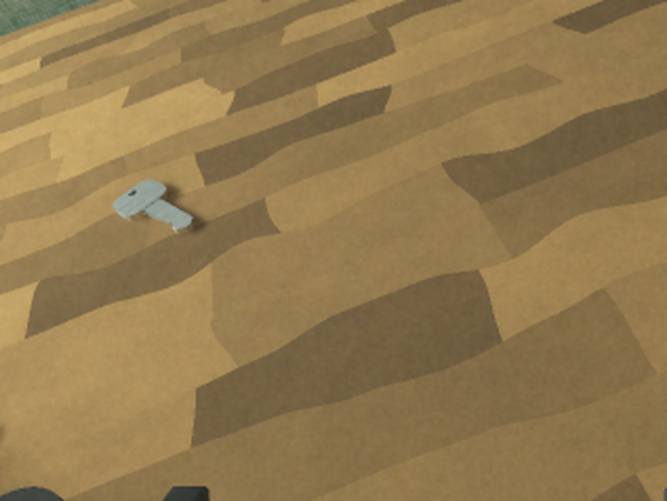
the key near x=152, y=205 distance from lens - 31 centimetres.
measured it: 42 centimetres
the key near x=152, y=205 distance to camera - 42 centimetres.
